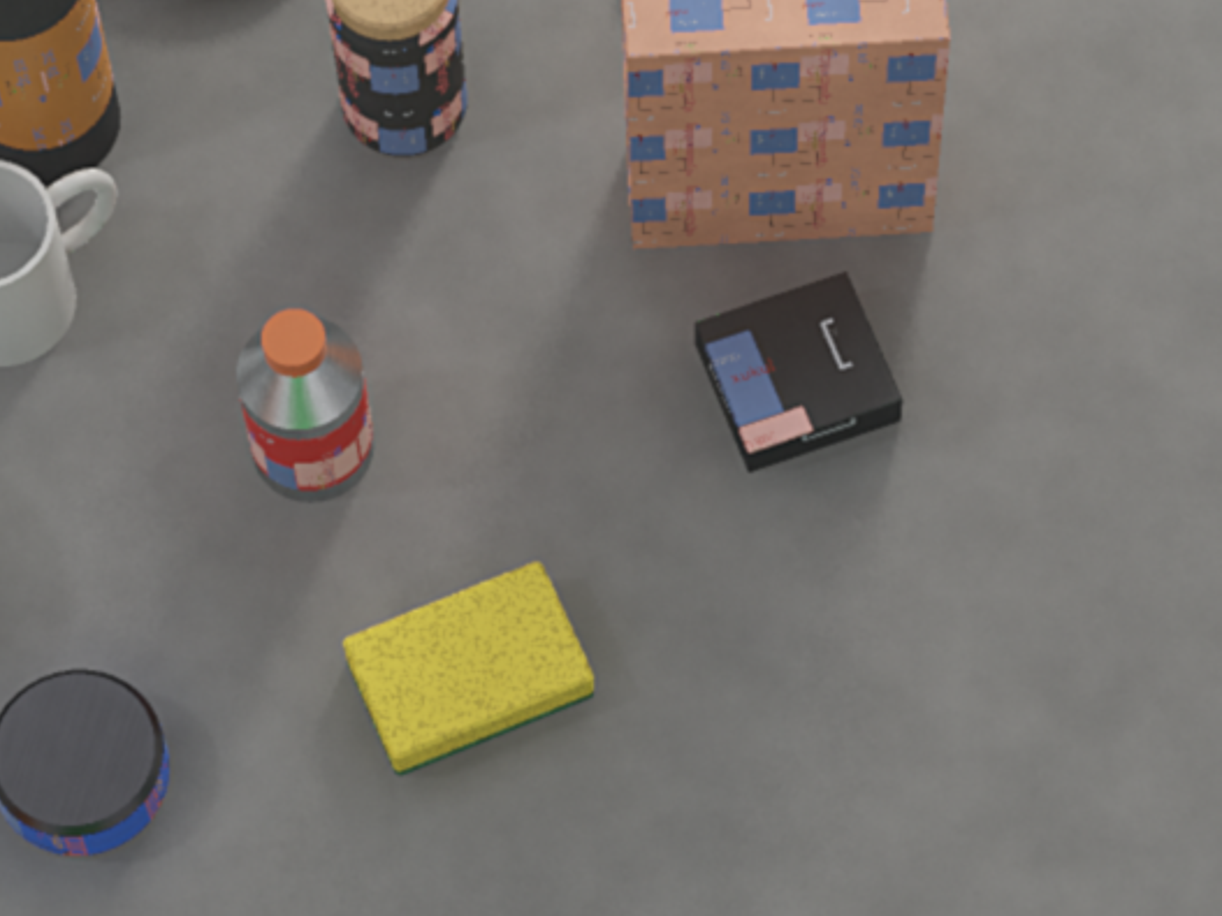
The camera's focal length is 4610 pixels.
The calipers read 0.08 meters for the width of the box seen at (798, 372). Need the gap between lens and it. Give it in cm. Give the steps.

Actual size ≈ 8.0 cm (given)
Edge pixels: (719, 399), (876, 344)
Apparent size = √((876 − 719)² + (399 − 344)²) = 166 px
Distance from the camera = focal length × actual size / apparent size = 4610 × 8.0 / 166 = 222.2 cm
